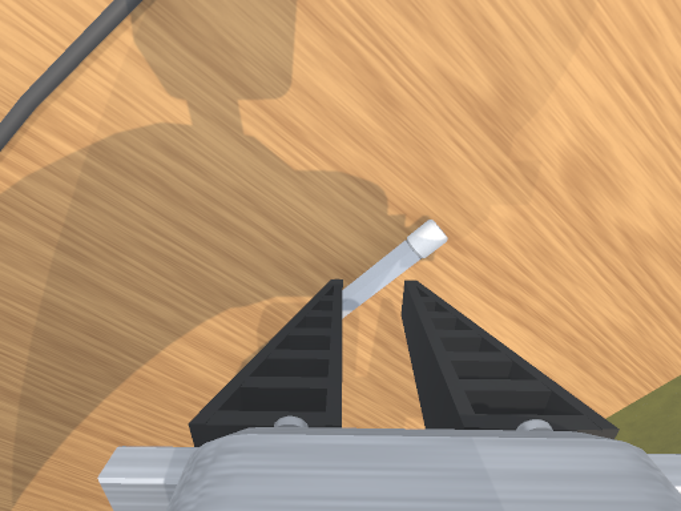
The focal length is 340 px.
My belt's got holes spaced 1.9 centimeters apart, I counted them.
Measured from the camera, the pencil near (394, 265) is 13 centimeters away.
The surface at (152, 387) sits 17.2 centimeters from the camera.
